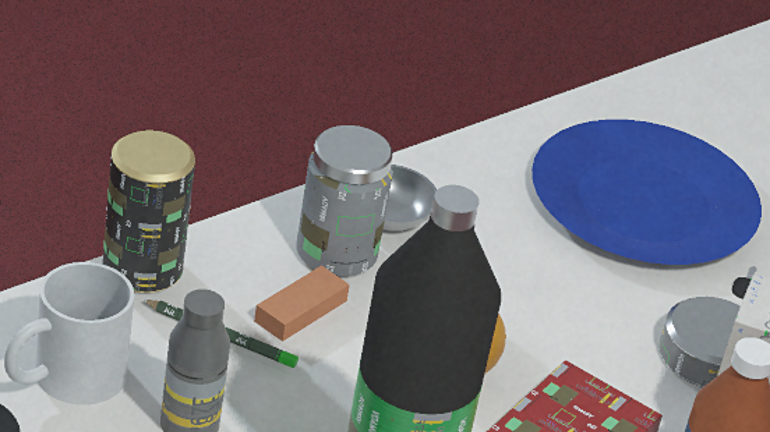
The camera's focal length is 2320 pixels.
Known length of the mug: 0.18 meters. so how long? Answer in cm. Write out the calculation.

Physical size = 18.0 cm (given)
Answer: 18.0 cm
